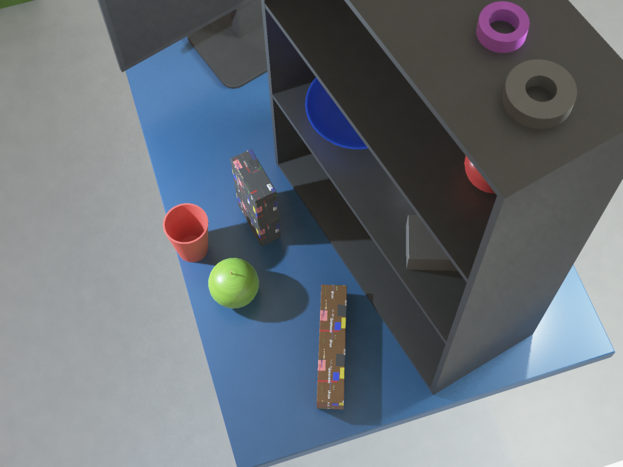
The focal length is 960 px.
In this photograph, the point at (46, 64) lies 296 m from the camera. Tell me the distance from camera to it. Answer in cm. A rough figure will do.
That 296 m doesn't fit this picture. I'd estimate 296cm.
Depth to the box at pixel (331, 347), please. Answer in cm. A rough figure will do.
Around 154cm
